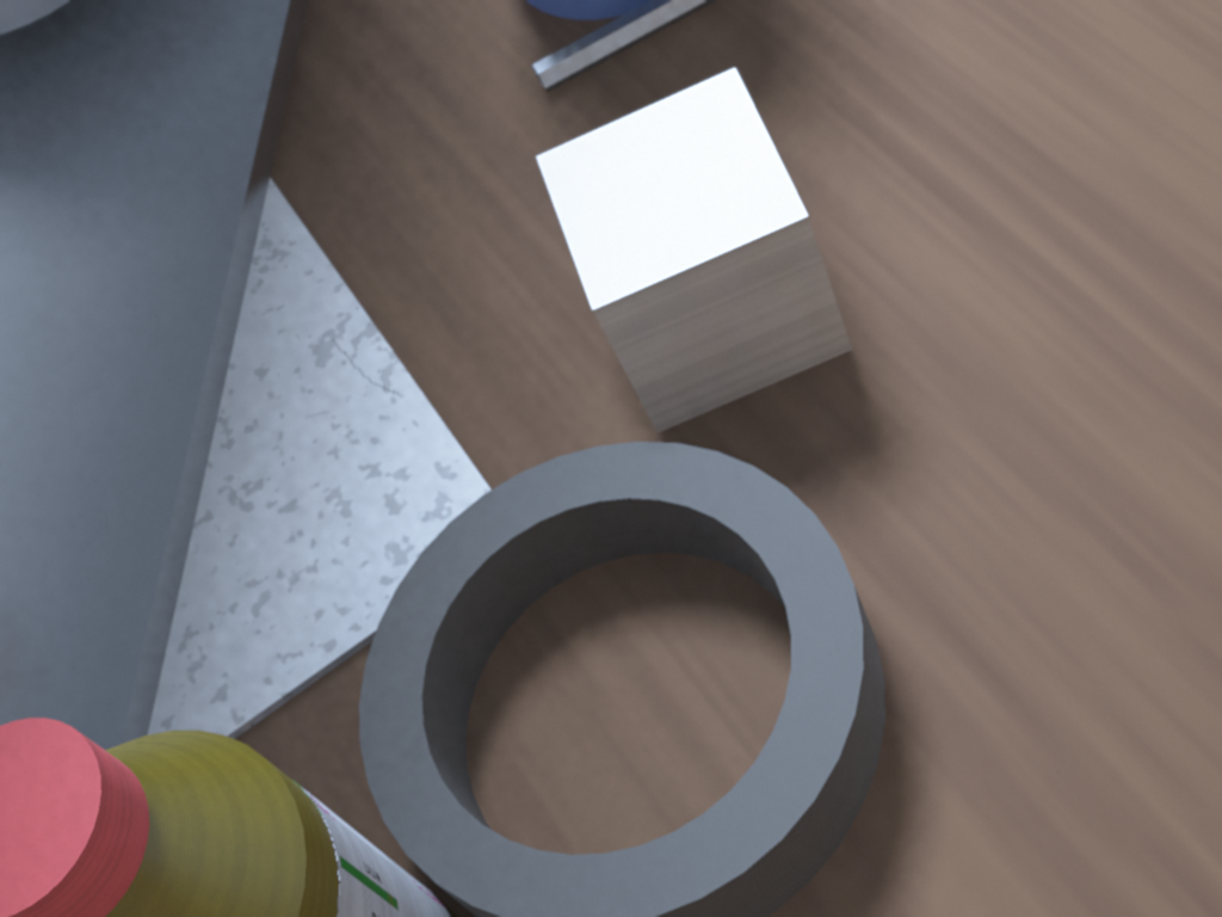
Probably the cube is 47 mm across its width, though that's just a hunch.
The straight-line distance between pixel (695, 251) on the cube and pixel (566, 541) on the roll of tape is 68 mm.
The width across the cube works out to 48 mm.
